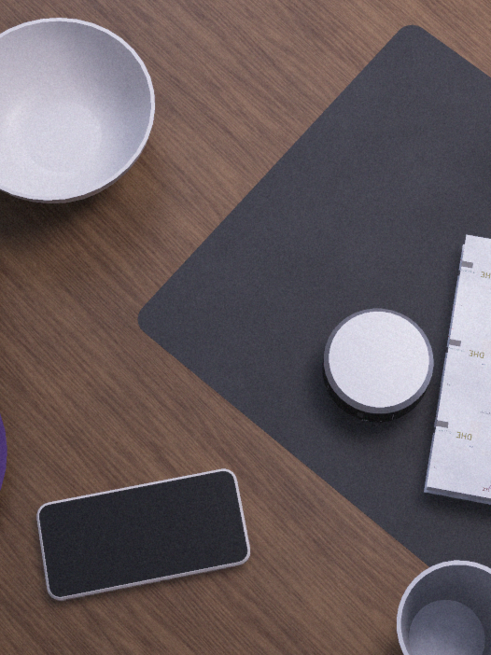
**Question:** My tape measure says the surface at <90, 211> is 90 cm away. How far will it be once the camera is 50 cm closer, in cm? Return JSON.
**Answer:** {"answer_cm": 40}

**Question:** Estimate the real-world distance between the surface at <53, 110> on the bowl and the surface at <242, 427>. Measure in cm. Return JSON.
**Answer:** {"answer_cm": 24.6}

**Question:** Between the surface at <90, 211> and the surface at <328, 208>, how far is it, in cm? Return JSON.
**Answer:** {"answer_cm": 15.2}

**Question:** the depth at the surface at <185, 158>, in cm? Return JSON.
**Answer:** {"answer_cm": 91.1}

